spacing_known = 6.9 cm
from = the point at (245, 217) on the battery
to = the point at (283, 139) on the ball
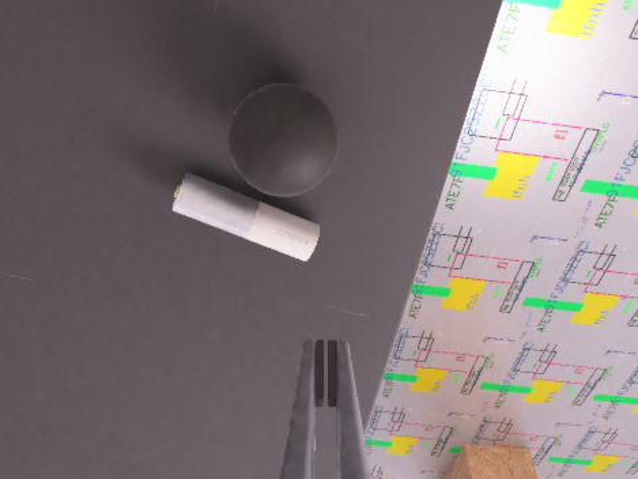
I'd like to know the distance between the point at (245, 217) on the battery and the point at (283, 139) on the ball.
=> 6.9 cm.
